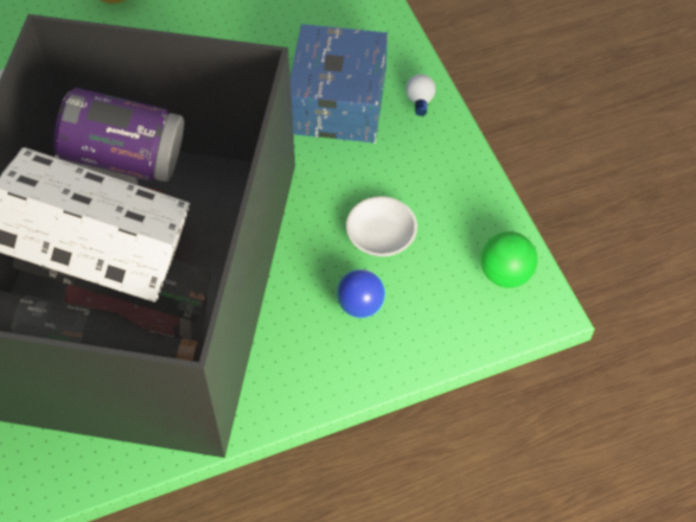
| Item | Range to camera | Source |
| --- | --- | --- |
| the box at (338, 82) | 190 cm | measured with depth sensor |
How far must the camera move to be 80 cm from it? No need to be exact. 110 cm
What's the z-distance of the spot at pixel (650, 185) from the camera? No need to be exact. around 319 cm
